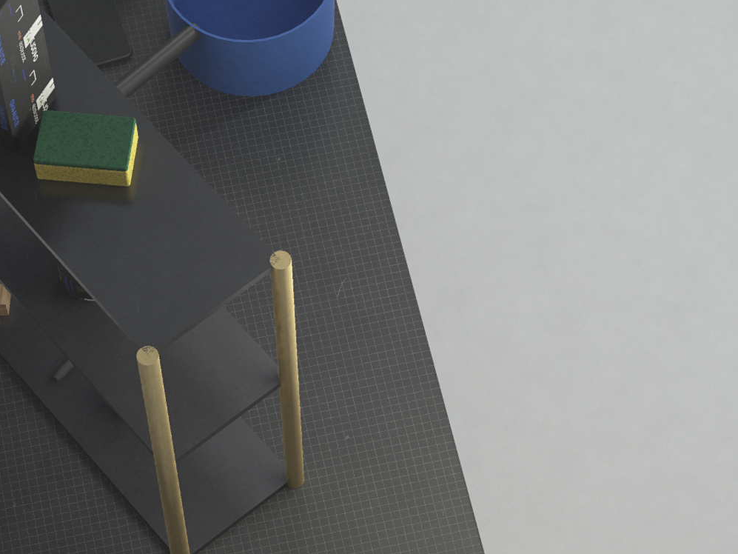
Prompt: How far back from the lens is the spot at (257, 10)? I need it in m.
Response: 3.12

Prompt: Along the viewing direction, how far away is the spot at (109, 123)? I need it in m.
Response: 2.44

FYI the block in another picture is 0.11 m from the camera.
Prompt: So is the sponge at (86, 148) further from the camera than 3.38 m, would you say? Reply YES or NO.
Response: NO.

